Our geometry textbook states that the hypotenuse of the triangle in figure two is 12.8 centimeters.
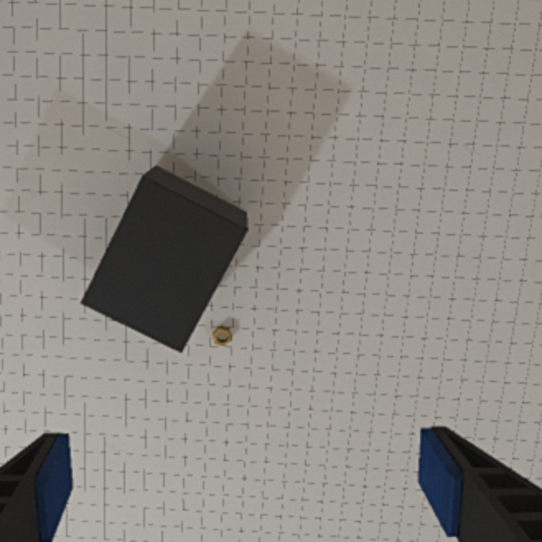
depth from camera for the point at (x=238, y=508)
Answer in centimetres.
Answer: Around 49.8 centimeters
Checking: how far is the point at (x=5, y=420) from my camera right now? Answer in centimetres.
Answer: Around 46.7 centimeters
